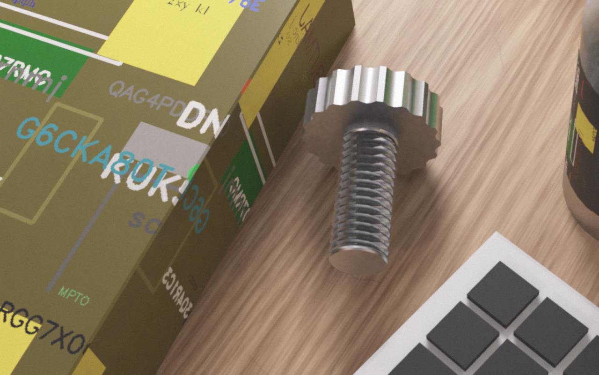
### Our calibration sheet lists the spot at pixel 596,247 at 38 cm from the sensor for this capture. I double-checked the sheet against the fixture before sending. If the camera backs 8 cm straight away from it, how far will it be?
46 cm

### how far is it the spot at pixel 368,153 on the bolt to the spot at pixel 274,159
5.6 cm

